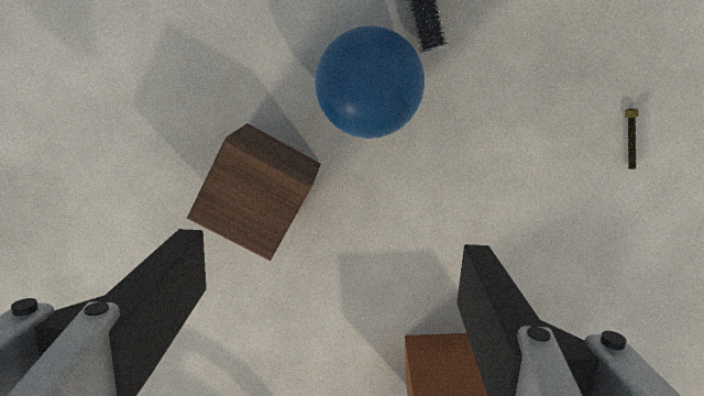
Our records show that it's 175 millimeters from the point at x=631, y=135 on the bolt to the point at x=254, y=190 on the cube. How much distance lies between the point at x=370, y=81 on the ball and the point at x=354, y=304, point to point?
Straight-line distance, the point at x=370, y=81 on the ball to the point at x=354, y=304: 129 millimeters.

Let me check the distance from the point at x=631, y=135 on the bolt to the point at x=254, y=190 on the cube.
The Euclidean distance from the point at x=631, y=135 on the bolt to the point at x=254, y=190 on the cube measures 175 millimeters.

